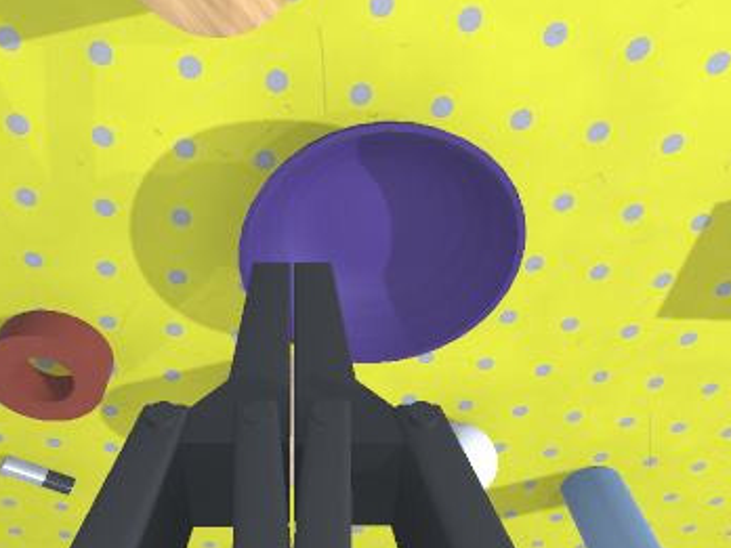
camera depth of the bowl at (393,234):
25.7 centimeters.
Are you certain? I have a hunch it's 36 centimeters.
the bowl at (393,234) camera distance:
25.7 centimeters.
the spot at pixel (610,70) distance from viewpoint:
23 centimeters.
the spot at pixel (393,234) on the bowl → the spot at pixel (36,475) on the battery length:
26.6 centimeters.
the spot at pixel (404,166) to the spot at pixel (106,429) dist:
23.4 centimeters.
